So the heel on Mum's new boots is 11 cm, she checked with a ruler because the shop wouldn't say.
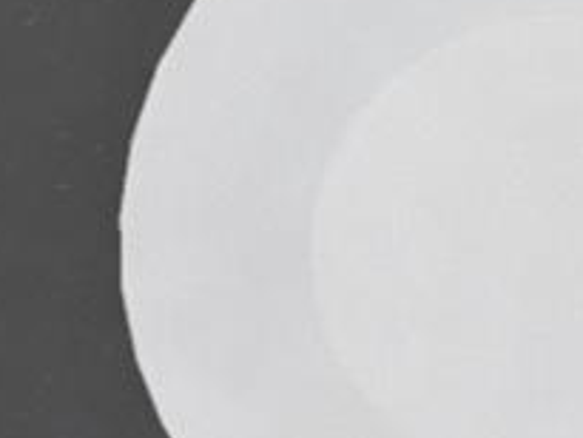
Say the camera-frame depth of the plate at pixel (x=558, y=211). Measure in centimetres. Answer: Roughly 25cm.
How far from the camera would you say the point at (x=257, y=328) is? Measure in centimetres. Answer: 25.9cm from the camera.
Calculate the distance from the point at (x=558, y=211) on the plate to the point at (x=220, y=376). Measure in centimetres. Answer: Straight line: 10.6cm.
